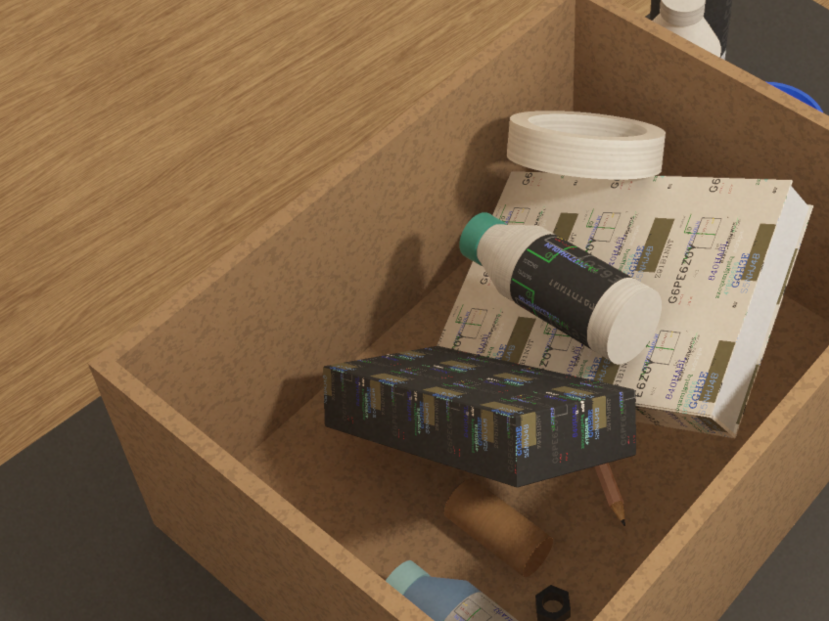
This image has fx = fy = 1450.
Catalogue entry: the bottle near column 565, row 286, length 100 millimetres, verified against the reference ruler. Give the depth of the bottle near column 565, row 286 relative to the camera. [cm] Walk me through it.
Physical size: about 10.0 cm (your figure)
Edge pixels: (465, 225), (651, 336)
Size in the image = sqrt((651 - 465)^2 + (336 - 225)^2) = 217 px
Depth = focal length * physical size / size in the image = 1450 * 10.0 / 217 = 66.8 cm
